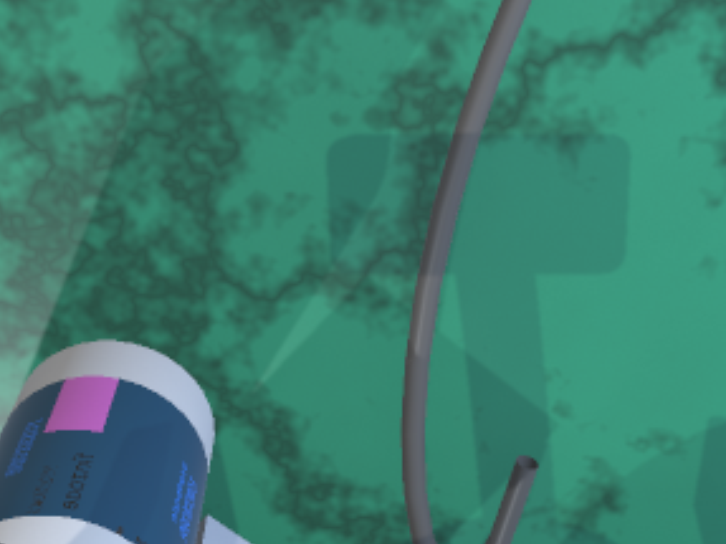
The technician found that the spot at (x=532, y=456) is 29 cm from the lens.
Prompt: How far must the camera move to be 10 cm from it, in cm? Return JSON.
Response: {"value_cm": 19}

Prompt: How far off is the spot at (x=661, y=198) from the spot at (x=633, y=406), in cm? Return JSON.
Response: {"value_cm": 5.1}

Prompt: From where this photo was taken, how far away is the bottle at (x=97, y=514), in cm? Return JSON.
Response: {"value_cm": 22.3}

